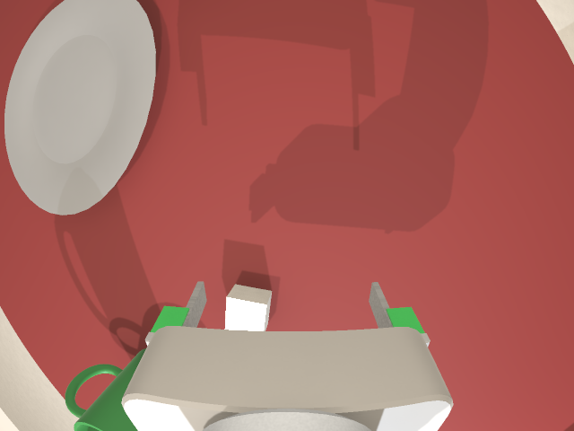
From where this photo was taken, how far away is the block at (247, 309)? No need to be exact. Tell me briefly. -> About 8 inches from the camera.
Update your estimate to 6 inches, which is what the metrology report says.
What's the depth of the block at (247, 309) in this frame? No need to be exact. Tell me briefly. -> The camera is 6 inches from the block at (247, 309).
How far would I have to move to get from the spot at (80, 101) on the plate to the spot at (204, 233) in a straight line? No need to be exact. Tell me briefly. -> 5 inches
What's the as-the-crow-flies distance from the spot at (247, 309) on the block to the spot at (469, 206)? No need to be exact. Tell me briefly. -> I get 5 inches.
